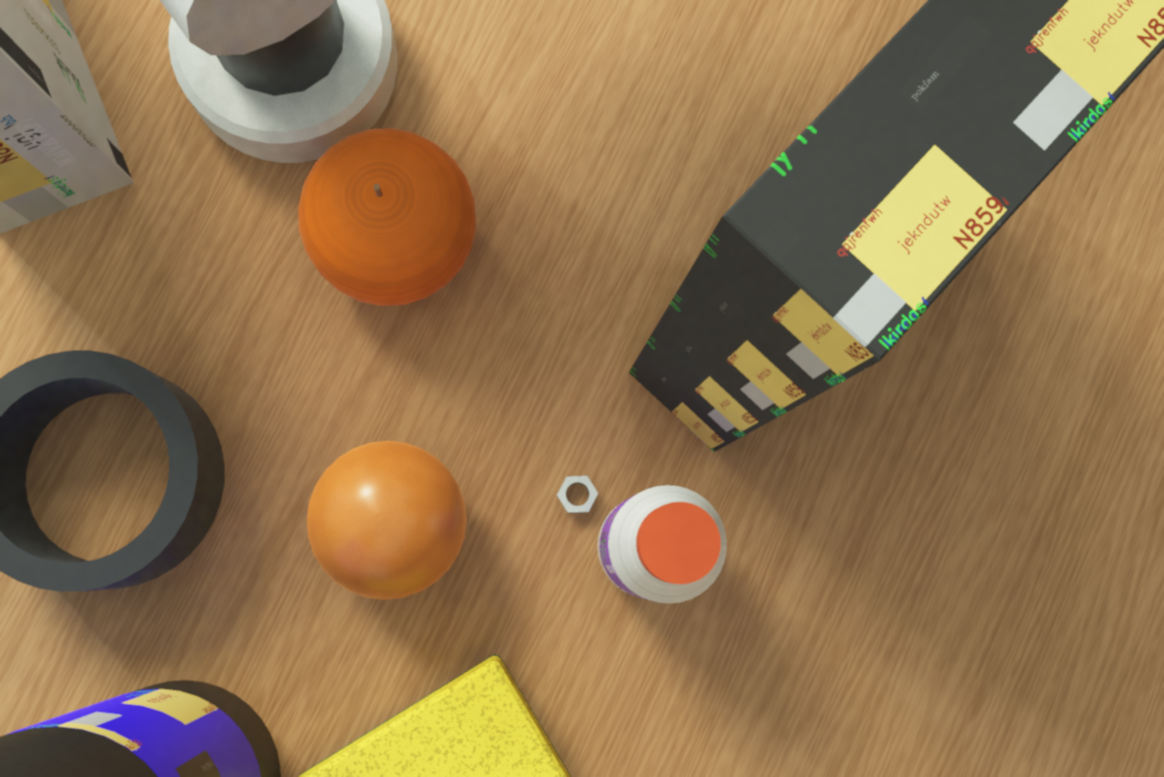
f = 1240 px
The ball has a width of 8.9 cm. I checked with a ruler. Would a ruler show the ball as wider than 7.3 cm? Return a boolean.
True
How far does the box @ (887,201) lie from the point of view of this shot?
43.8 cm.
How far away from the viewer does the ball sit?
The depth is 68.3 cm.
